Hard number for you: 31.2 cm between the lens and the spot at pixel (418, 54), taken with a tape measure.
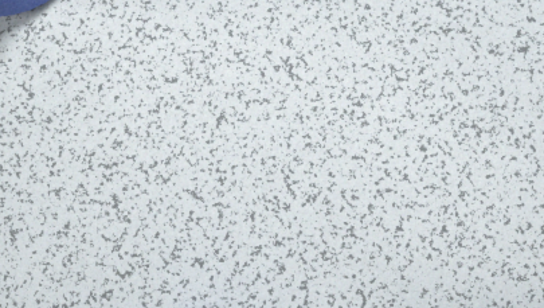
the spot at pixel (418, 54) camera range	31.2 cm
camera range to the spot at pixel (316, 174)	30.7 cm
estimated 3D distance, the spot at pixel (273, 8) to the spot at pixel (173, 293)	12.5 cm
